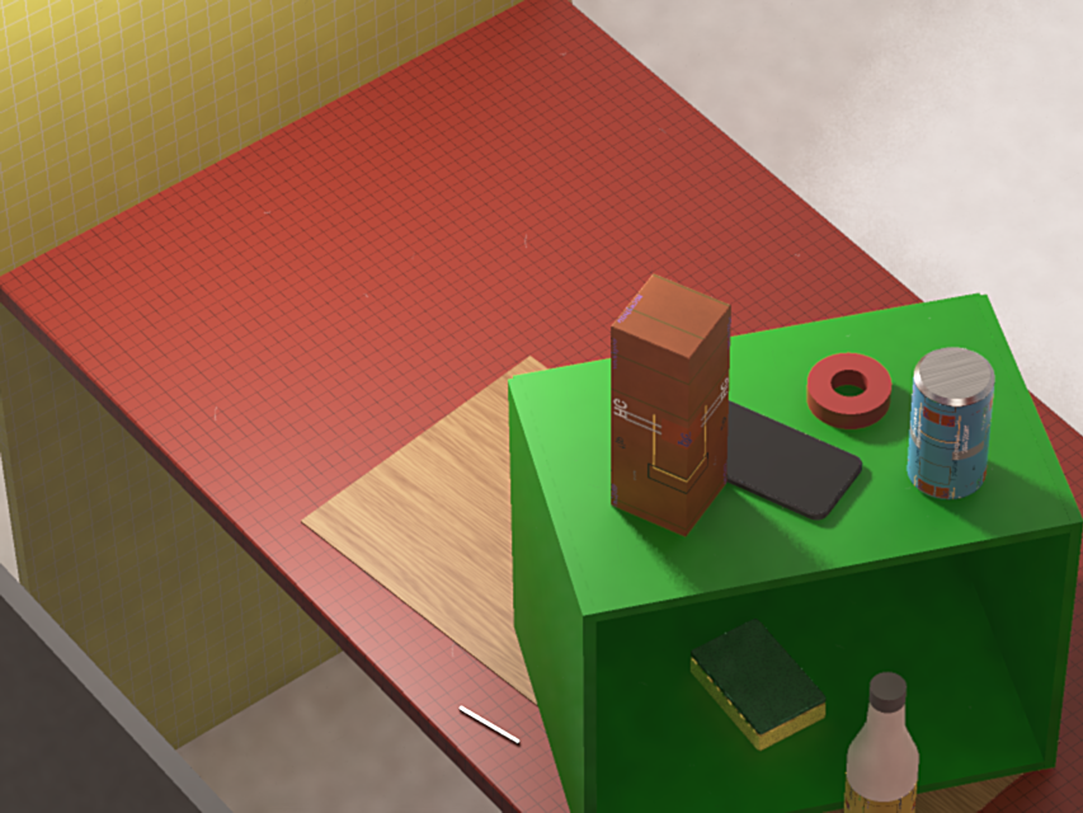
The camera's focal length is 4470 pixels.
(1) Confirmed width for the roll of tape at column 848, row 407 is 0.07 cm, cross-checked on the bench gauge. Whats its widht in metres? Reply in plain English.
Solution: That 0.07 cm doesn't fit this picture. I'd estimate 0.07 meters.
